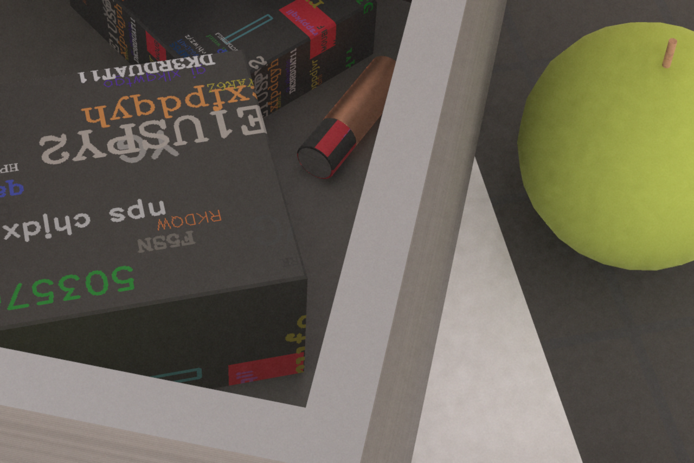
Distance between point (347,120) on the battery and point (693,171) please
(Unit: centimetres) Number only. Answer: 12.1
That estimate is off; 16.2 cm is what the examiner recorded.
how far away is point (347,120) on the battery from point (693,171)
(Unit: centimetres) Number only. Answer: 16.2
